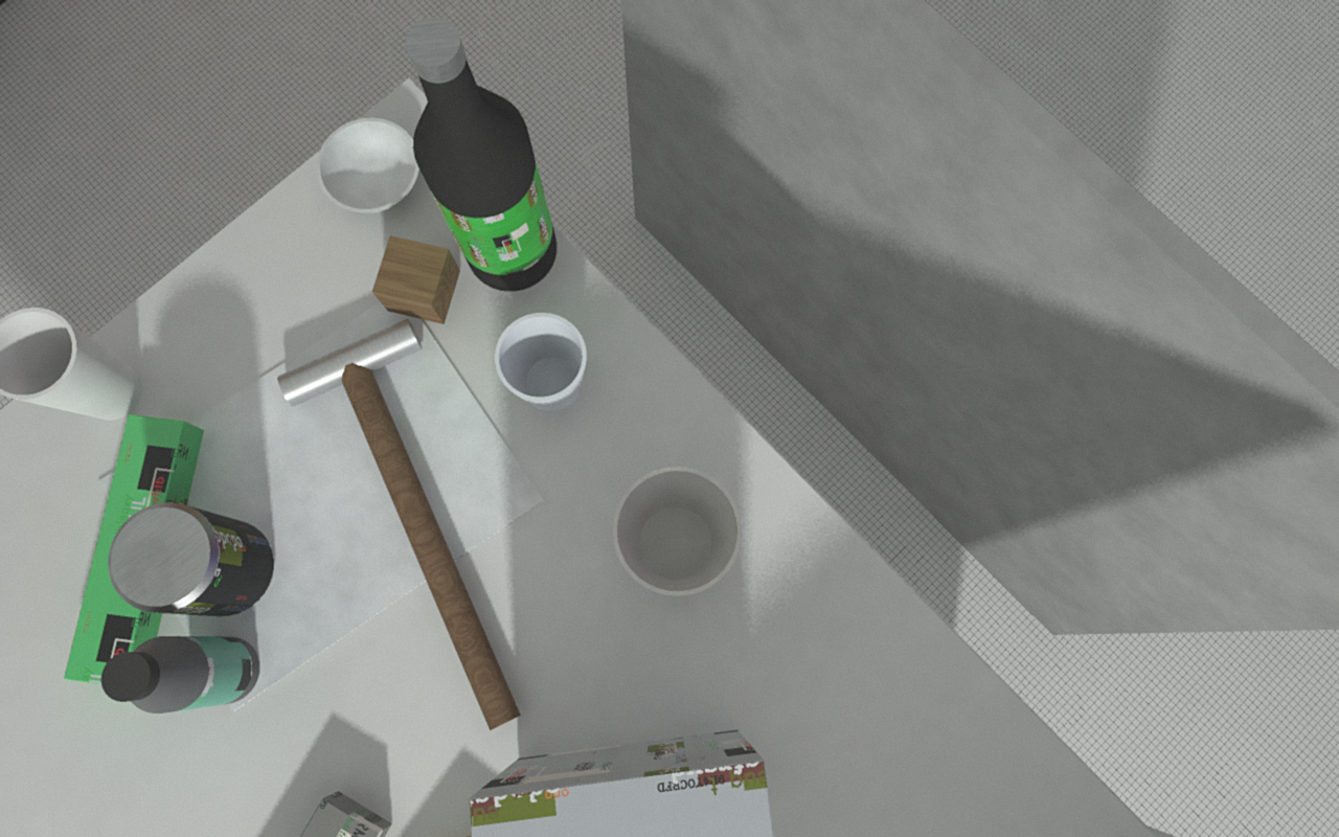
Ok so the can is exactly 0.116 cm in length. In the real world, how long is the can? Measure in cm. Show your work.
0.116 cm can't be right, so I'll go by the picture.
Distance from the camera ≈ 73.0 cm
Edge pixels: (109, 554), (273, 564)
Apparent span = √((273 − 109)² + (564 − 554)²) = 164 px
Focal length ≈ 1030 px
Real span = distance from the camera × apparent span ÷ focal length = 73.0 × 164 ÷ 1030 = 11.6 cm
